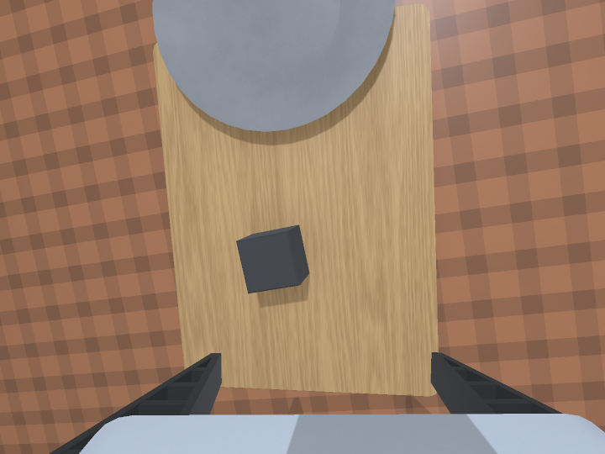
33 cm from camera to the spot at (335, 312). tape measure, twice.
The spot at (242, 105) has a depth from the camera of 31 cm.
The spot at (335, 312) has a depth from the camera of 33 cm.
